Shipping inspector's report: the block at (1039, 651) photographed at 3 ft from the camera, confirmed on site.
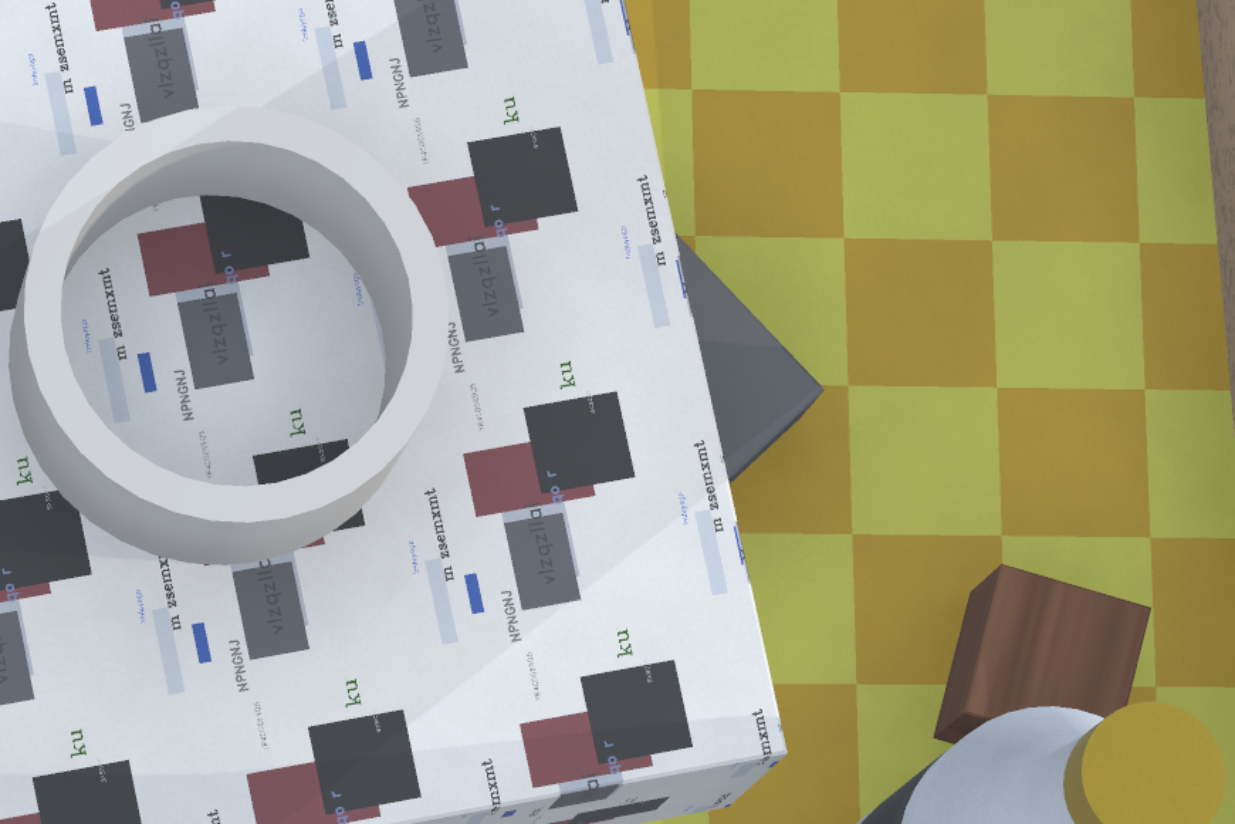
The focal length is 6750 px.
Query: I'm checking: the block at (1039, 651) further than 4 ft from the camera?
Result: no
